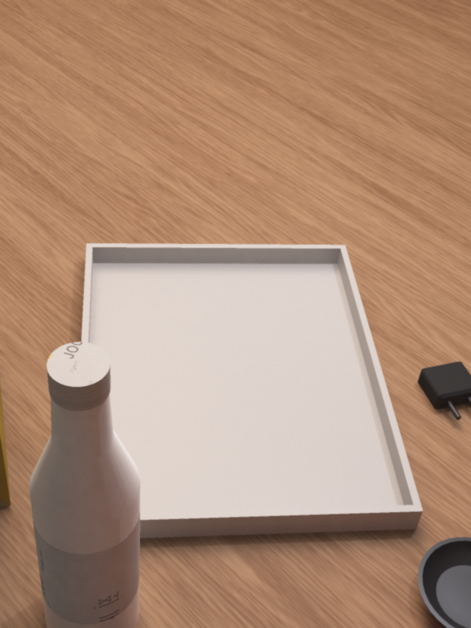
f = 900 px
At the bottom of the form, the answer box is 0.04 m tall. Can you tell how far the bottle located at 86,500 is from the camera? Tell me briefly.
0.46 m, roughly.
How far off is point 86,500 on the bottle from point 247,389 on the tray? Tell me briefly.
0.29 m or so.
